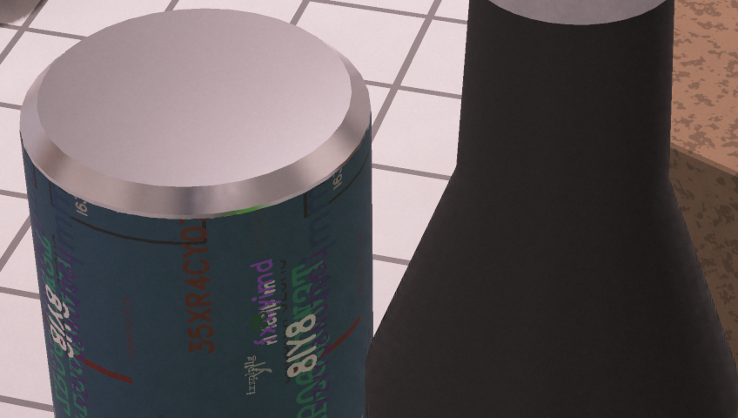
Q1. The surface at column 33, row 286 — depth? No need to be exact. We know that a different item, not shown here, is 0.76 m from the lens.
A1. Measured from the camera, the surface at column 33, row 286 is 0.61 m away.

